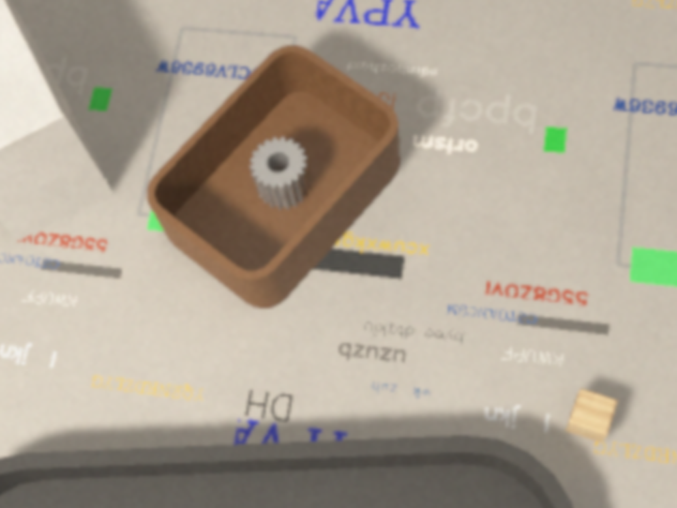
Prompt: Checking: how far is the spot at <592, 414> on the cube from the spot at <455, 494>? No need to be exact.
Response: 7 cm.

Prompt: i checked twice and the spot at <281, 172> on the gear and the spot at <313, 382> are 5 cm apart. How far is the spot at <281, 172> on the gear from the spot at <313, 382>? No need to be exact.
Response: 5 cm.

